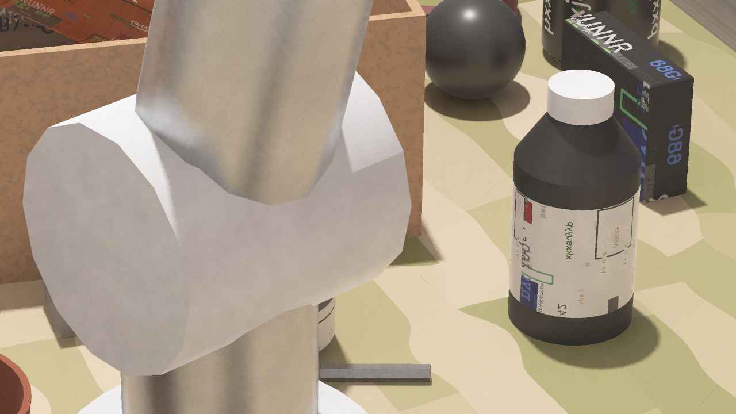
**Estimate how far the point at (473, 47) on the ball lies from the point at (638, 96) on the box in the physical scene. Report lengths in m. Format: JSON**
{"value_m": 0.118}

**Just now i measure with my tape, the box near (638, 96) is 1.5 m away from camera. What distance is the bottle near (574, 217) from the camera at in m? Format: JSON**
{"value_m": 1.37}

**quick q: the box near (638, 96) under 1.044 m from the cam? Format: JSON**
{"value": false}

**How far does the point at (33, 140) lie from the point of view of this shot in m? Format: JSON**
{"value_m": 1.413}

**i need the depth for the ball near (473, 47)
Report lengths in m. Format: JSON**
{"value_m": 1.583}

